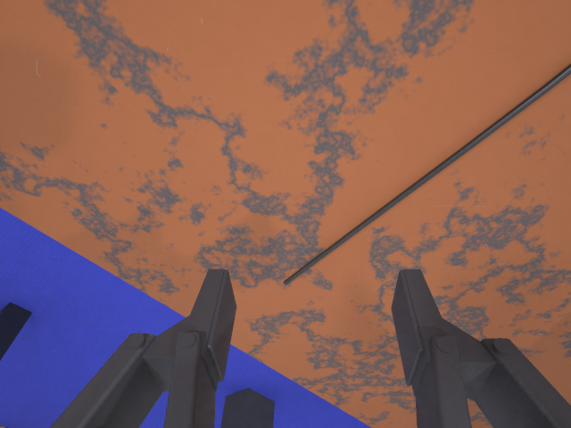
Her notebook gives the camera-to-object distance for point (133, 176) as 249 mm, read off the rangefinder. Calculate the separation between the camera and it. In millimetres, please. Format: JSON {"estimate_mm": 249}
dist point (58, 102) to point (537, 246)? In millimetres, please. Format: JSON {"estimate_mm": 339}
